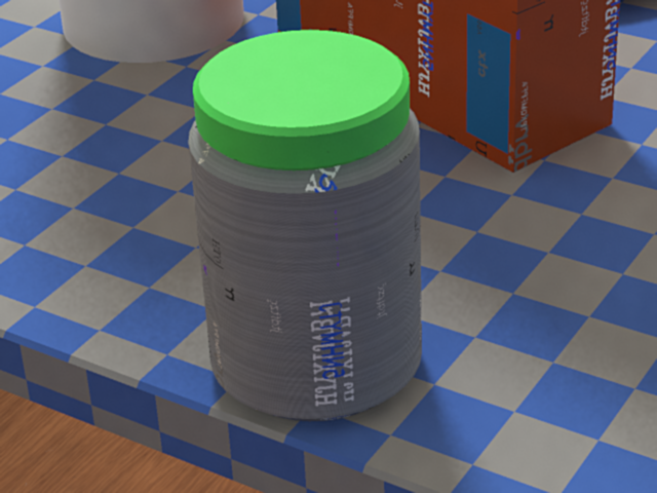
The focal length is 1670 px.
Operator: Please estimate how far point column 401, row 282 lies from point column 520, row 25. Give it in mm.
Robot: Around 155 millimeters.
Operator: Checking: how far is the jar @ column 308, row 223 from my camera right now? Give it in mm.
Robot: Around 505 millimeters.
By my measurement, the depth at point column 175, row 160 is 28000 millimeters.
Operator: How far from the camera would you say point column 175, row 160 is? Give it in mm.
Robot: That 28000 millimeters doesn't fit this picture. I'd estimate 701 millimeters.
